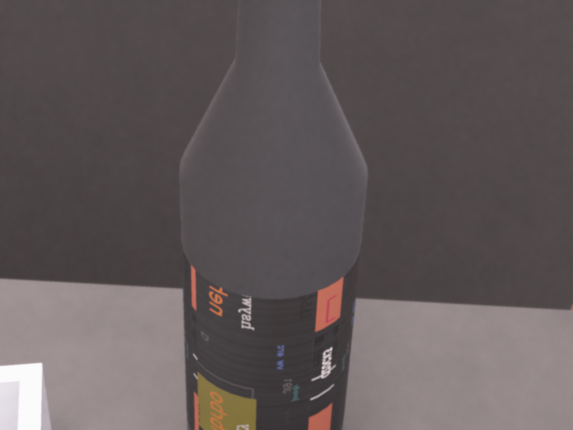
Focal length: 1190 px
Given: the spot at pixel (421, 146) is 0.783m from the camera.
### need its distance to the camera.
0.783m

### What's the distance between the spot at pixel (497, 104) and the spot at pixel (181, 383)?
0.332m

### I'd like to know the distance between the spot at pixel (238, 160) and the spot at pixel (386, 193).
0.453m

